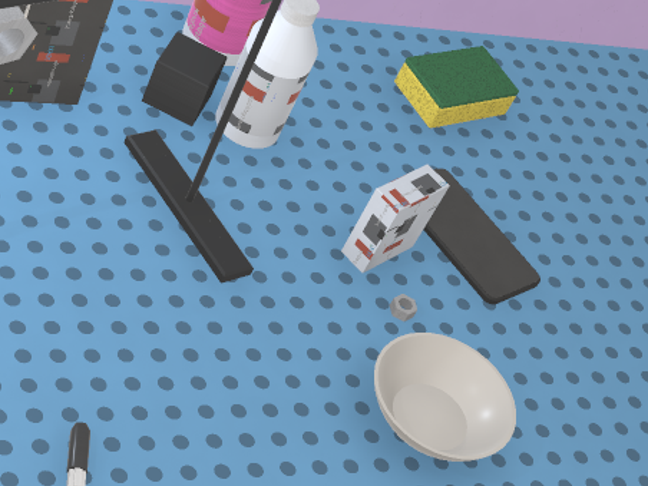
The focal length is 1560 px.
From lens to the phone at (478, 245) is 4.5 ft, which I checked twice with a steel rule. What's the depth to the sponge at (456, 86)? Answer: The camera is 4.8 ft from the sponge at (456, 86).
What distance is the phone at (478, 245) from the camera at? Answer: Depth: 4.5 ft.
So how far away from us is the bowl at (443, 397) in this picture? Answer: 4.1 ft.
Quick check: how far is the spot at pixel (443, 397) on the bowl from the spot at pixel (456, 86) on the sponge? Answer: It comes to 1.2 ft.
